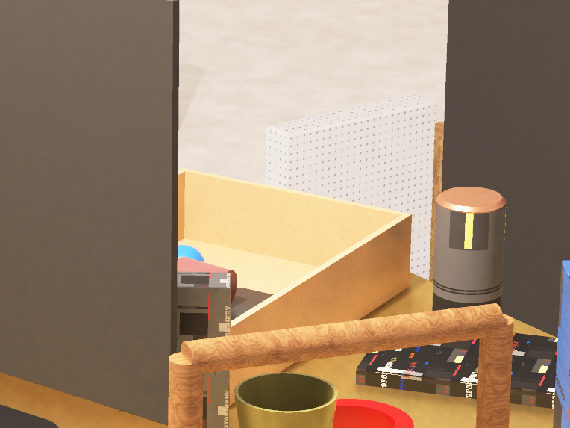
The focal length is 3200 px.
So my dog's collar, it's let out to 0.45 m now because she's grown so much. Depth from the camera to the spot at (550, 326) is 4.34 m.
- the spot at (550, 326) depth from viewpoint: 4.34 m
